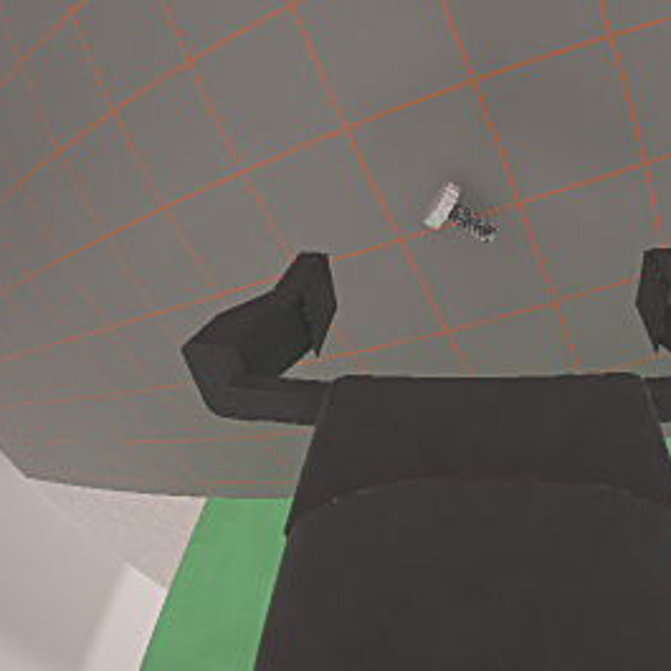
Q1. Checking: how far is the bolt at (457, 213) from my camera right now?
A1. 18.4 centimeters

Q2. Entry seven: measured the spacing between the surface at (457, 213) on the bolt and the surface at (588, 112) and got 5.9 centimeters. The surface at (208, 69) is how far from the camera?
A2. 17.2 centimeters

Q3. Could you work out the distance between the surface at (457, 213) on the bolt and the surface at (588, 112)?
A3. 5.9 centimeters

